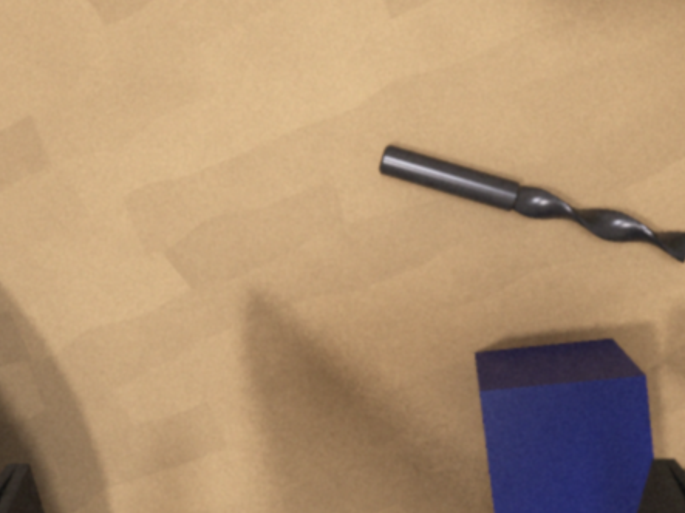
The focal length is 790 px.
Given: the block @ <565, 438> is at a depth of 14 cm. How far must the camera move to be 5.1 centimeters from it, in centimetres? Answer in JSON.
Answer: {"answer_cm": 8.9}
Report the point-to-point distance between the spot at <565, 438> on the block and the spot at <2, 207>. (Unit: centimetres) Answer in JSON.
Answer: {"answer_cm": 13.1}
